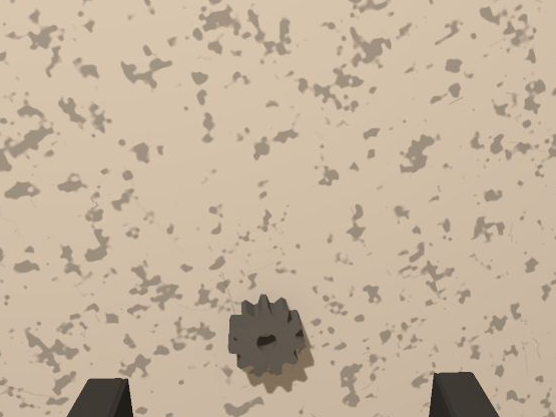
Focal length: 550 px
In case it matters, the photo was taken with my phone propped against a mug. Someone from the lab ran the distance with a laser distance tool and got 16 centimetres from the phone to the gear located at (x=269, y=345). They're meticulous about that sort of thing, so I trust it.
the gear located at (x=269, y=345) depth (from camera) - 16 centimetres
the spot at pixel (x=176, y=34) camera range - 14 centimetres
